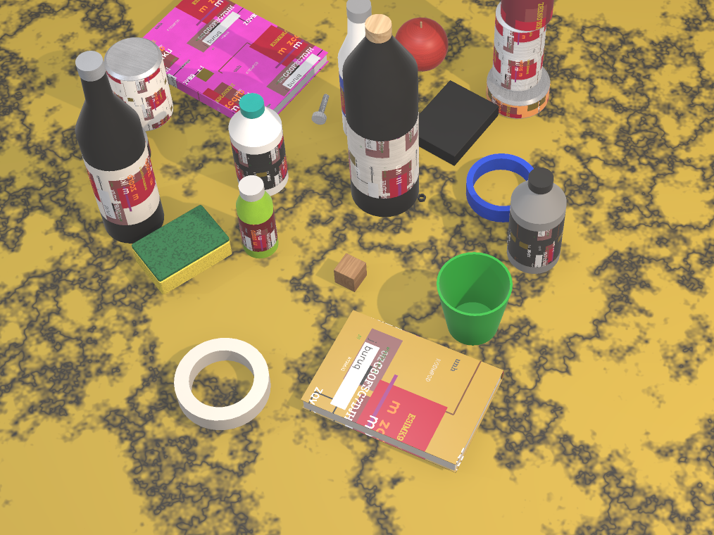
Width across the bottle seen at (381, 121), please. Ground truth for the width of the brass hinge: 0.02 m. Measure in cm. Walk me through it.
Depth: about 174.1 cm
Endpoints: (345, 115), (417, 115)
Apparent size = 417 - 345 = 72 px
Focal length: about 1470 px
Real size = depth * apparent size / focal length = 174.1 * 72 / 1470 = 8.5 cm
